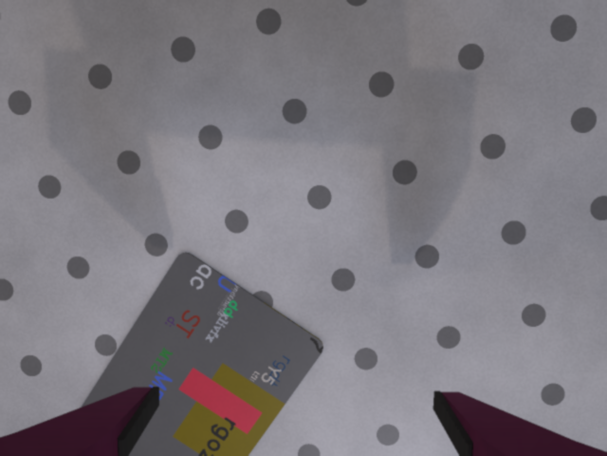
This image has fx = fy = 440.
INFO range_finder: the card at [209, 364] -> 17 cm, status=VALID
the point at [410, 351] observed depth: 16.7 cm.
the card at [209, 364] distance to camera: 17 cm.
